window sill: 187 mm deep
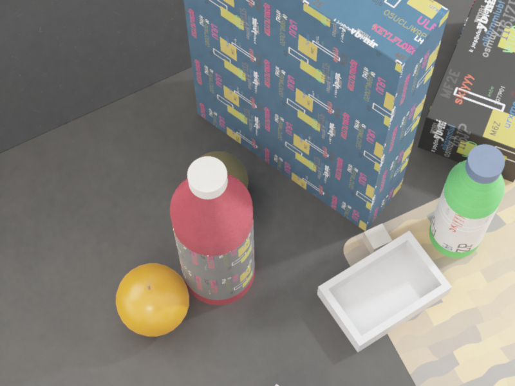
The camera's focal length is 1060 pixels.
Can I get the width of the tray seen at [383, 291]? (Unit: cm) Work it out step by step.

Depth ≈ 96.9 cm
Opposite edges: (364, 259), (404, 321)
Size in pixels = √((404 - 364)² + (321 - 259)²) = 74 px
Physical size = depth · size in pixels / focal length = 96.9 · 74 / 1060 = 6.8 cm
